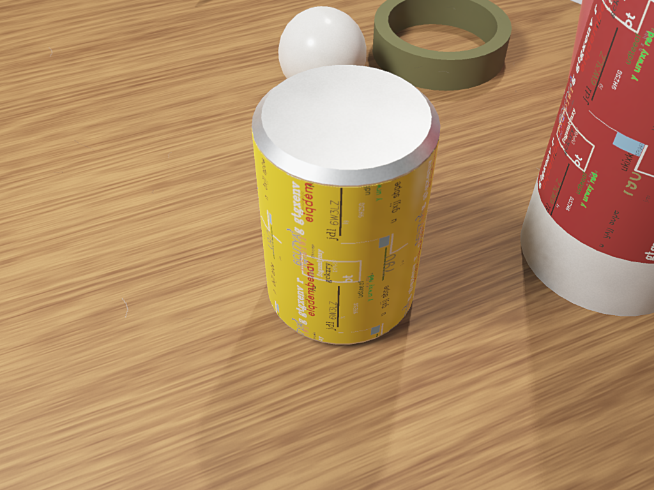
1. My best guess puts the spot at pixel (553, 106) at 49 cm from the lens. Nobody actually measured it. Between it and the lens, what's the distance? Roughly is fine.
45 cm or so.
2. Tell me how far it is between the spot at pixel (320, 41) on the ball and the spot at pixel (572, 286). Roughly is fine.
roughly 20 cm
